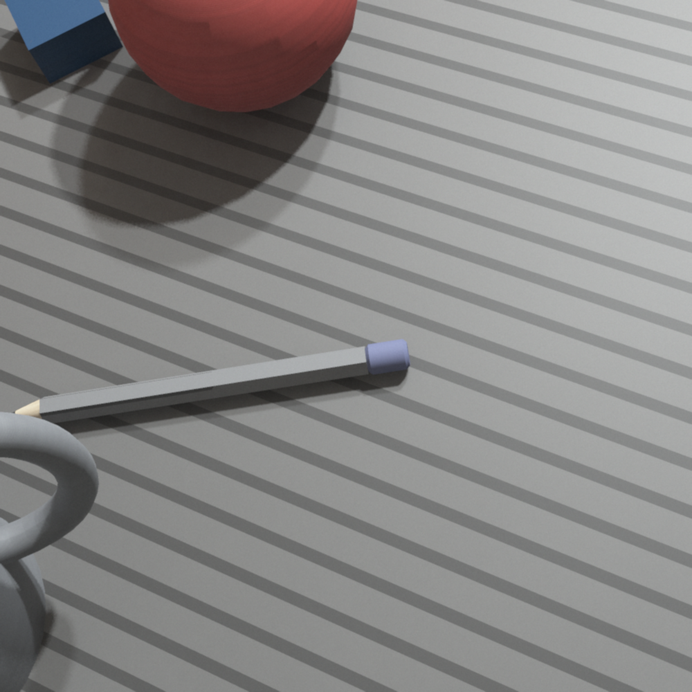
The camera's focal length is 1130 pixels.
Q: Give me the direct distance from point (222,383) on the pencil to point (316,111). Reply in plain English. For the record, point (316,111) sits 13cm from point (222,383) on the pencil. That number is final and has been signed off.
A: 13cm
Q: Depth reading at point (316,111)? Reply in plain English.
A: 47.7cm from the camera.
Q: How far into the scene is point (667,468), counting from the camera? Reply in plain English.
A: Depth: 39.6cm.
